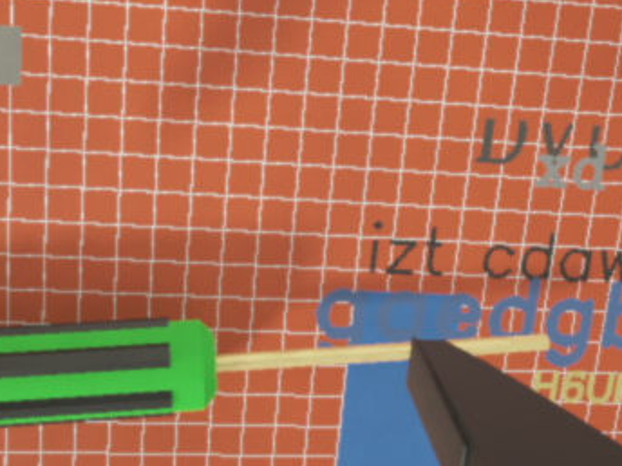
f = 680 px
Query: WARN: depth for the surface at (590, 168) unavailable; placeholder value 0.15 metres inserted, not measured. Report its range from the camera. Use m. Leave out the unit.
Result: 0.182
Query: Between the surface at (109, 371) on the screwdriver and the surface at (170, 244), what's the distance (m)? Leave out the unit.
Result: 0.034
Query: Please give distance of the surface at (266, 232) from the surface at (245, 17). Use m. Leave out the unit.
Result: 0.051
